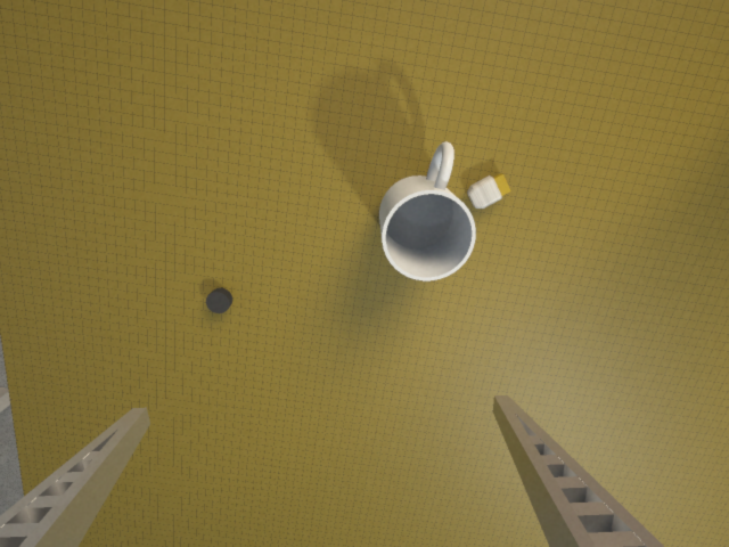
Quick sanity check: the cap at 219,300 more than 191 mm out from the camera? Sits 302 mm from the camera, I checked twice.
Yes.

